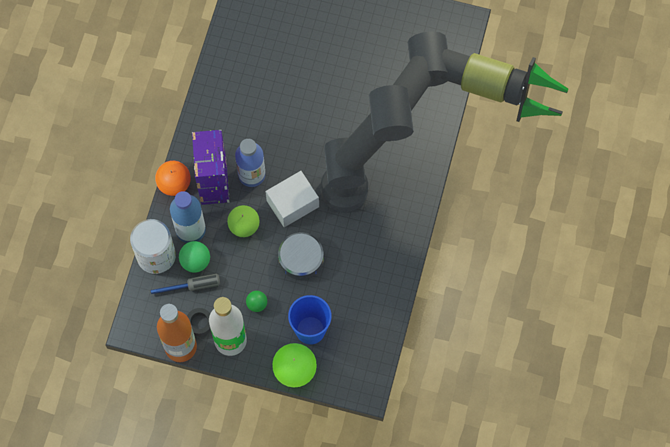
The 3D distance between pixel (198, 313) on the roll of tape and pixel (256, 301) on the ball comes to 0.11 meters.
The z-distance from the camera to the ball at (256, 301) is 3 meters.
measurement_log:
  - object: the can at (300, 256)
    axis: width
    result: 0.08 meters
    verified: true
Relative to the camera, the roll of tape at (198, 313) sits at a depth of 2.87 meters.
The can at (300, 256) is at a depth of 2.88 meters.
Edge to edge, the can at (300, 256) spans 0.08 meters.
